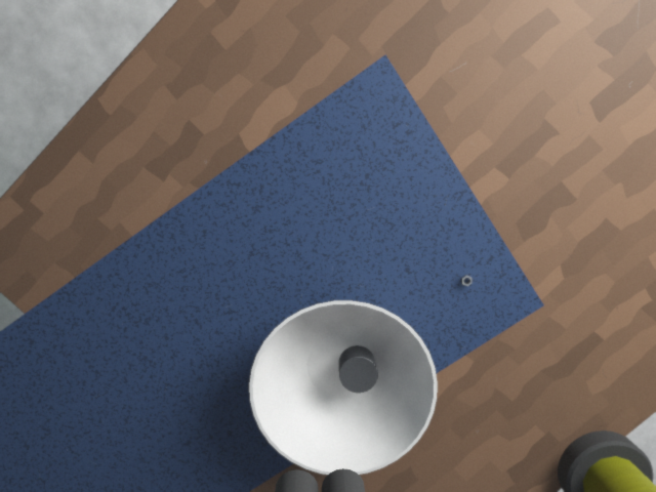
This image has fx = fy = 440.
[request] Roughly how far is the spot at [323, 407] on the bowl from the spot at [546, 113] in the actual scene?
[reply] Measured point to point, the spot at [323, 407] on the bowl and the spot at [546, 113] are 36.2 cm apart.
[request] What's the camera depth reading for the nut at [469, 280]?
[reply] The nut at [469, 280] has a depth from the camera of 43.9 cm.
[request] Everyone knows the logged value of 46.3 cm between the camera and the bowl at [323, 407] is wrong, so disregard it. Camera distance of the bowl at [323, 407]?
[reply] The depth of the bowl at [323, 407] is 45.8 cm.
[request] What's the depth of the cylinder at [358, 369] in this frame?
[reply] Relative to the camera, the cylinder at [358, 369] sits at a depth of 42.4 cm.
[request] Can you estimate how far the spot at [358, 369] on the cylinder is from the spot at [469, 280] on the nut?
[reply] Between the spot at [469, 280] on the nut and the spot at [358, 369] on the cylinder, the distance is 14 cm.
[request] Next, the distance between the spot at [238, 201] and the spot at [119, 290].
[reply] A straight line from the spot at [238, 201] to the spot at [119, 290] would be 15.1 cm long.
